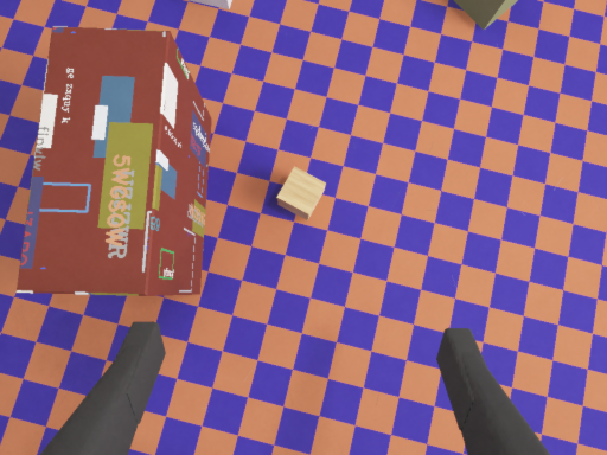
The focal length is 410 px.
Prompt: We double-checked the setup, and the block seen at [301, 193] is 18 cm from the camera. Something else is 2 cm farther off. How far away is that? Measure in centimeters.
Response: 20 cm

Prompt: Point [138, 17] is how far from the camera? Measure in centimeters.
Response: Roughly 21 cm

